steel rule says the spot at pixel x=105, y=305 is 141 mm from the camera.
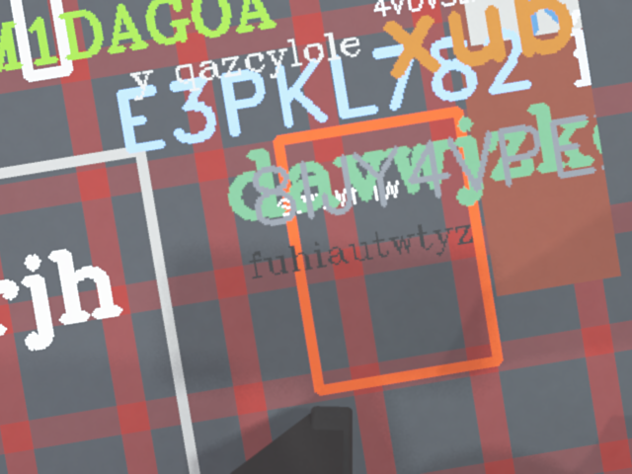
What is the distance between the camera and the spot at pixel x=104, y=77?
140 mm.
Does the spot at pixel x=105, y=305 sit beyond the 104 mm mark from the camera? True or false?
True.
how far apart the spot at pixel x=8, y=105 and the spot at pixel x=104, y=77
24 mm.
